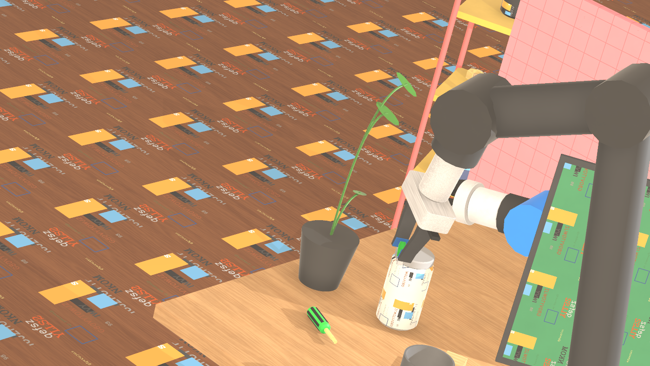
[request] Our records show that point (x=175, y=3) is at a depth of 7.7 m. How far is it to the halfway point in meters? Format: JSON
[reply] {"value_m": 3.85}
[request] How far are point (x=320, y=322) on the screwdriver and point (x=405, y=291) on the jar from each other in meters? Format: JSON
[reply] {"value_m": 0.19}
